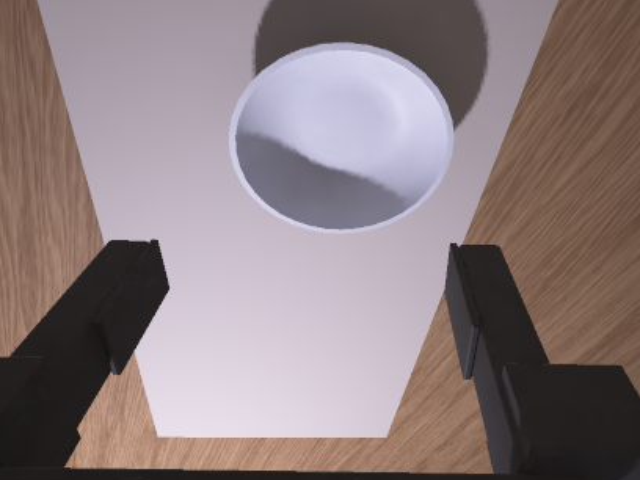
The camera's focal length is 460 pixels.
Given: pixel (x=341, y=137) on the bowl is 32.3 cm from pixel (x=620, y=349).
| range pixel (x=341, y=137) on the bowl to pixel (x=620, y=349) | 32.3 cm |
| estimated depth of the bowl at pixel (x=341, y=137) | 23.9 cm |
